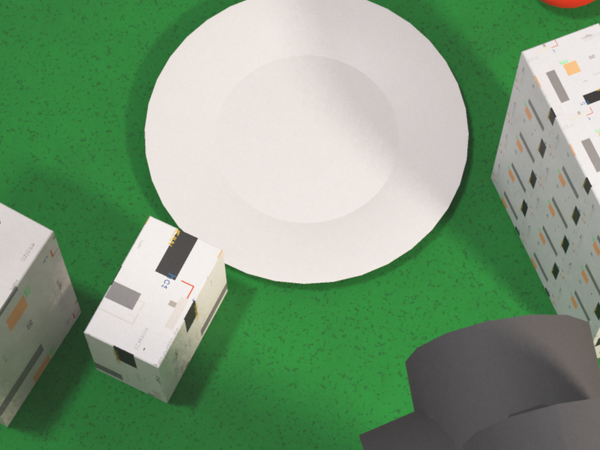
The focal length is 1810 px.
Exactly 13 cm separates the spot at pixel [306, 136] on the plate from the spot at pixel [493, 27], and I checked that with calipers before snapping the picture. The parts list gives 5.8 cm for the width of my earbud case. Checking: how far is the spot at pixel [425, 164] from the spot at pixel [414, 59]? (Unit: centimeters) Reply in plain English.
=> Straight-line distance, the spot at pixel [425, 164] to the spot at pixel [414, 59]: 6.5 cm.
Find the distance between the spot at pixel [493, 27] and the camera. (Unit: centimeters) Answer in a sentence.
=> Along the camera's viewing axis, the spot at pixel [493, 27] is 105.6 cm out.
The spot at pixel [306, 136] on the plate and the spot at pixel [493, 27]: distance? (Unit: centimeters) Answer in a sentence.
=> The Euclidean distance from the spot at pixel [306, 136] on the plate to the spot at pixel [493, 27] measures 13 cm.
